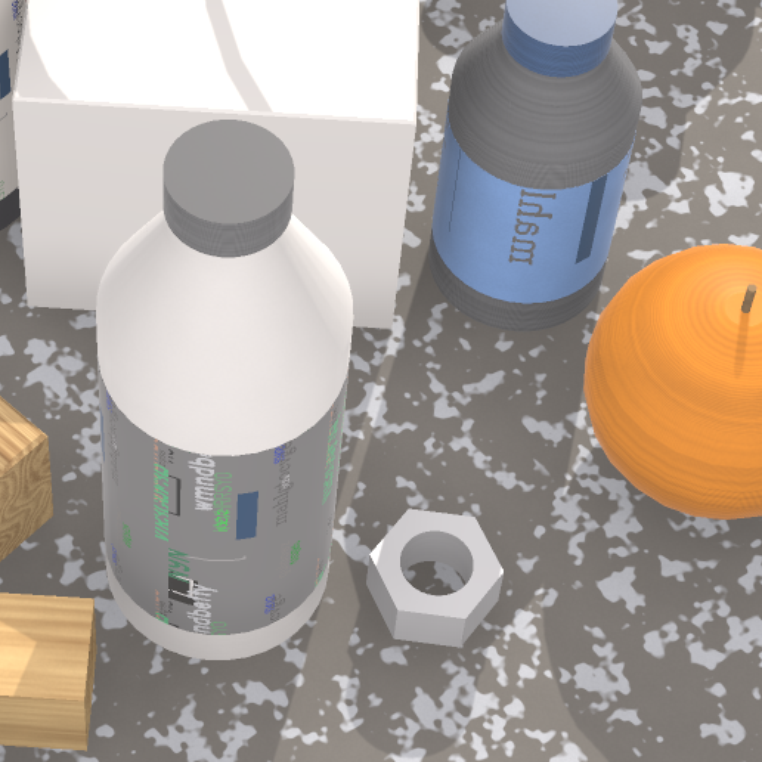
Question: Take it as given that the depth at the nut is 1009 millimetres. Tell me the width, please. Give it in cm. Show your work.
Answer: Distance = 100.9 cm (given)
Opposite edges: (367, 569), (499, 586)
Apparent span = sqrt((499 - 367)^2 + (586 - 569)^2) = 133 px
Focal length ≈ 2670 px
Physical span = distance * apparent span / focal length = 100.9 * 133 / 2670 = 5.0 cm
